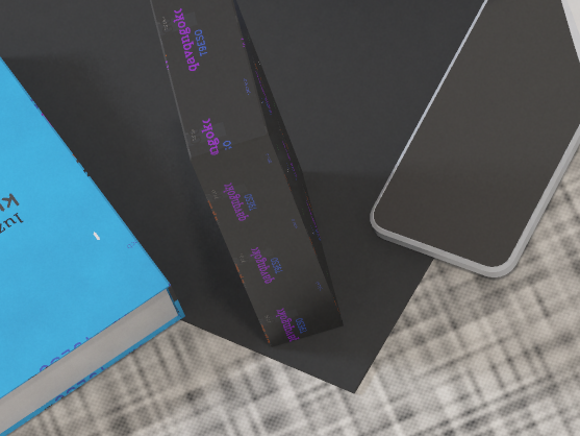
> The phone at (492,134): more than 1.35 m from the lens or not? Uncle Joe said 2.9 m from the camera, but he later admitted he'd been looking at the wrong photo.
yes
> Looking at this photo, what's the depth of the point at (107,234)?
2.08 m
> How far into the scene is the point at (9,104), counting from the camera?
2.12 m
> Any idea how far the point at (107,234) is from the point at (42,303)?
0.04 m
